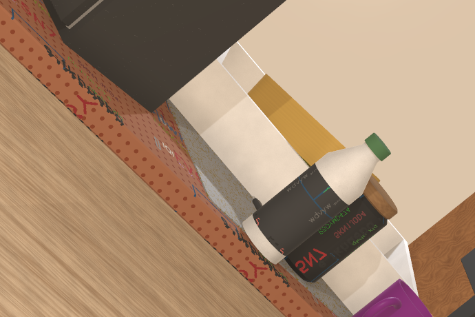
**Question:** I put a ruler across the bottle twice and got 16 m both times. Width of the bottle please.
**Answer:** 16 m can't be right. It looks like about 0.06 m.

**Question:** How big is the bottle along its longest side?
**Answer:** It comes to about 0.18 m.

